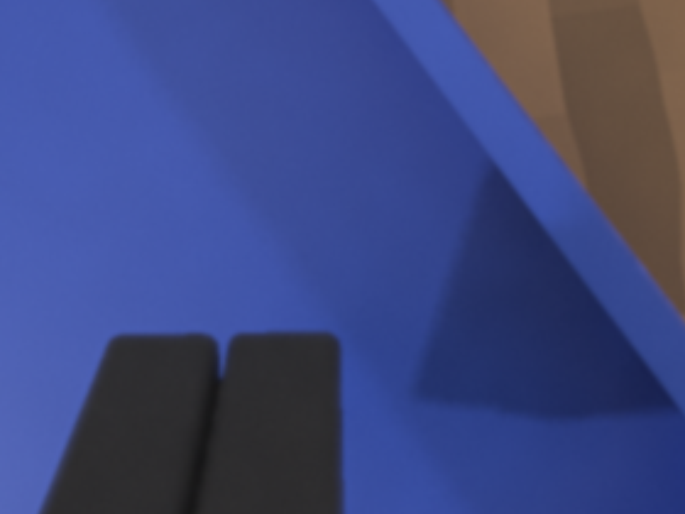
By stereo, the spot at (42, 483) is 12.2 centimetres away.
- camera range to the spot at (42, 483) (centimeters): 12.2
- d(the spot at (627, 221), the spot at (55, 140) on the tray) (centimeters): 5.6
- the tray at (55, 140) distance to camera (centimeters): 11.9
